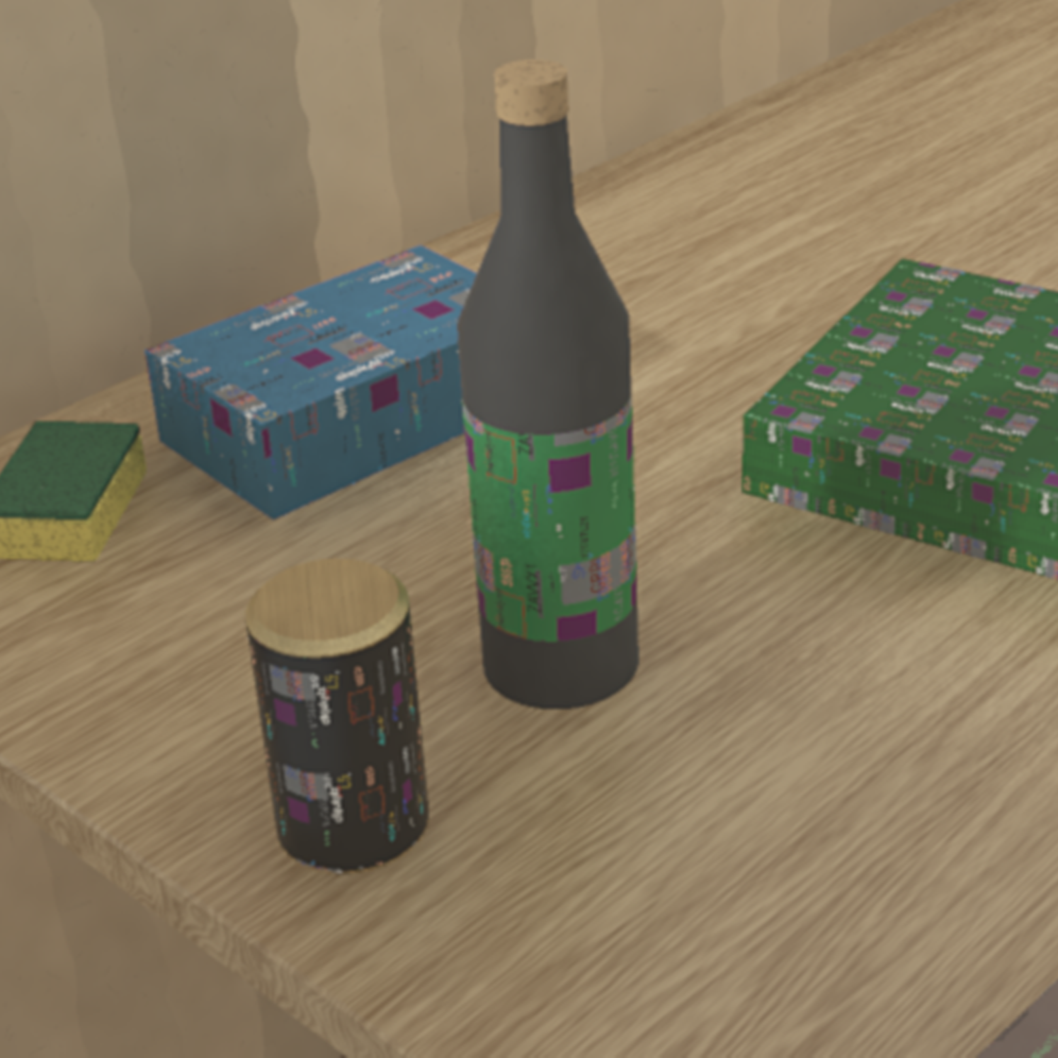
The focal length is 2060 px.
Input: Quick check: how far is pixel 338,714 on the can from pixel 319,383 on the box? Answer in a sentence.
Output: From pixel 338,714 on the can to pixel 319,383 on the box it is 32.7 centimetres.
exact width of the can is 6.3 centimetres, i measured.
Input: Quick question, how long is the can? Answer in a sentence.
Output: The span of the can along its longest direction is 13.2 centimetres.
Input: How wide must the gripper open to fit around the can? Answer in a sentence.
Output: The can measures 6.3 centimetres across.
